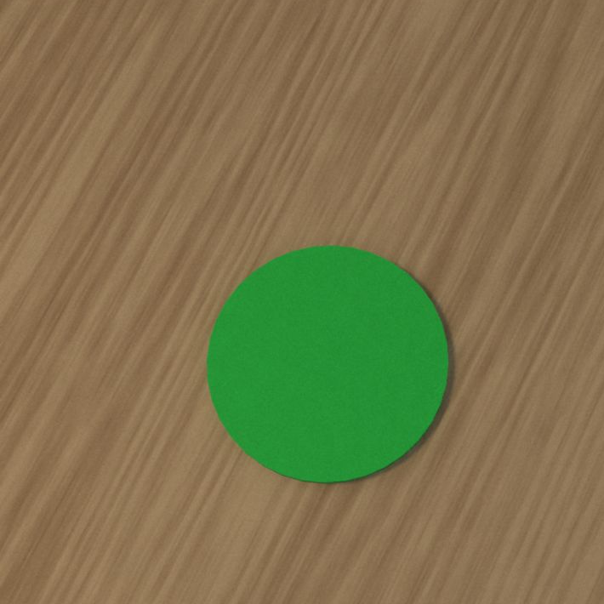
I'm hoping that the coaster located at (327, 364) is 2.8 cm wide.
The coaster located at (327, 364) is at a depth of 48.5 cm.
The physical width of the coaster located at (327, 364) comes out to 8.7 cm.
